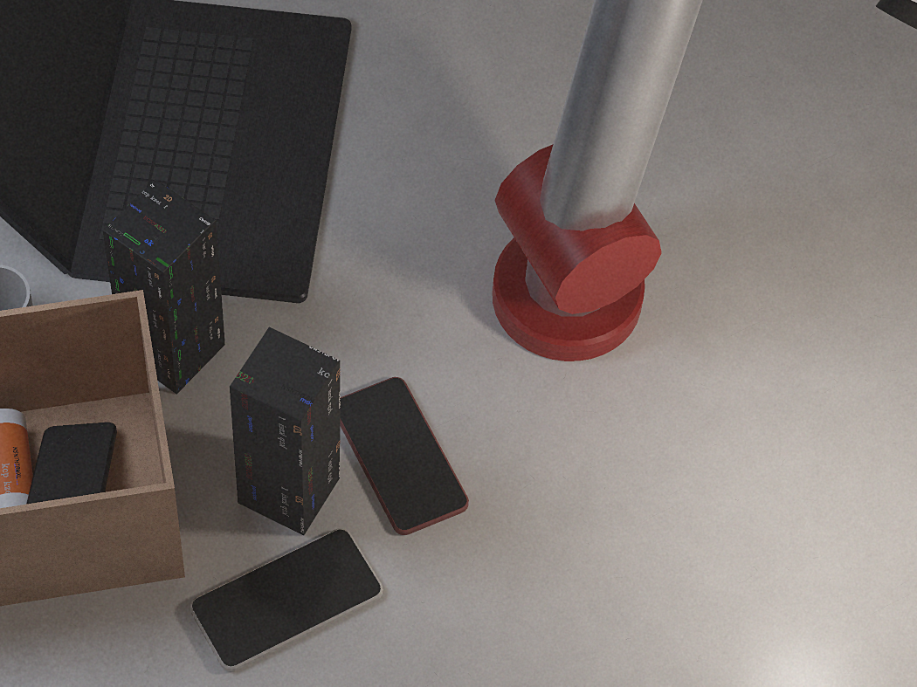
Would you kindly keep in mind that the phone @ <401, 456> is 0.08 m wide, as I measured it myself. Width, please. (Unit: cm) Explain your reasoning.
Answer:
True size ≈ 8.0 cm (from the question)
So the width is 8.0 cm.
